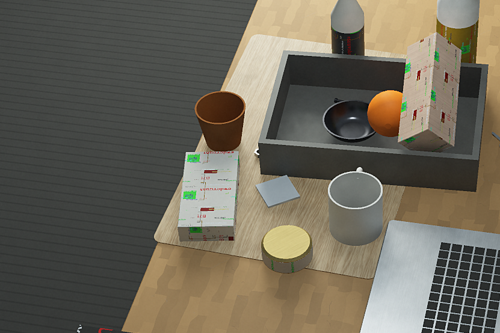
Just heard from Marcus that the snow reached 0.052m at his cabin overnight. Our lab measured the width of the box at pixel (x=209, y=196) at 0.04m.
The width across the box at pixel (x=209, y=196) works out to 0.04m.
